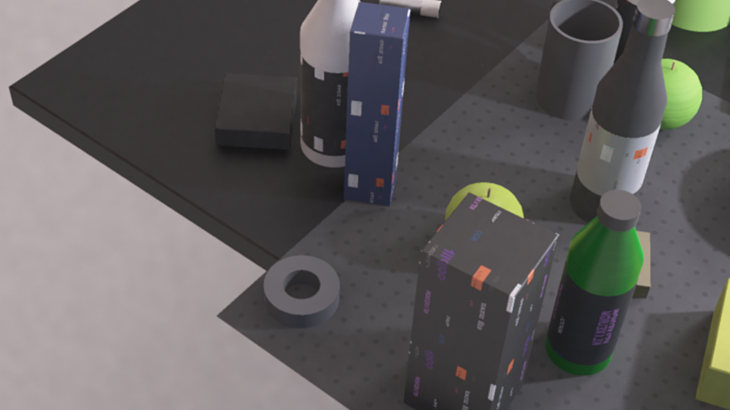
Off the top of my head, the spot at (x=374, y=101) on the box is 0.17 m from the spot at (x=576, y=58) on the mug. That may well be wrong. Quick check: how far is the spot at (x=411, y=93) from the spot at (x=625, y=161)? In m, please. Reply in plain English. It's about 0.263 m.
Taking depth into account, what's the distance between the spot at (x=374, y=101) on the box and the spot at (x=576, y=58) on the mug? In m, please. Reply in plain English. It comes to 0.235 m.
